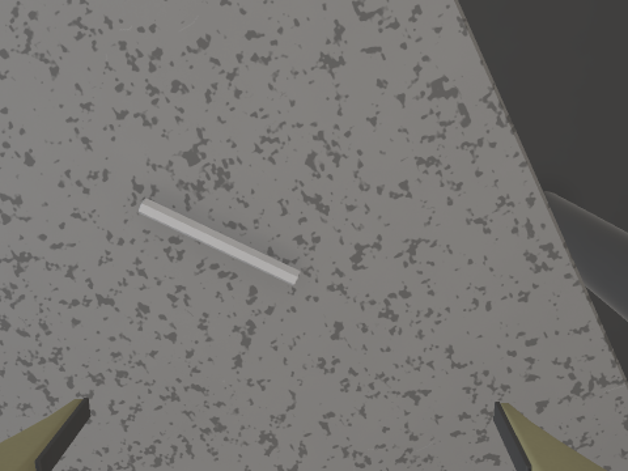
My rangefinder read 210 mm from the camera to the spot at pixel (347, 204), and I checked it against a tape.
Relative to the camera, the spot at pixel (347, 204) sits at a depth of 210 mm.
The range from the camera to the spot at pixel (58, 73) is 201 mm.
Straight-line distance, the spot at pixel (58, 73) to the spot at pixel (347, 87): 98 mm.
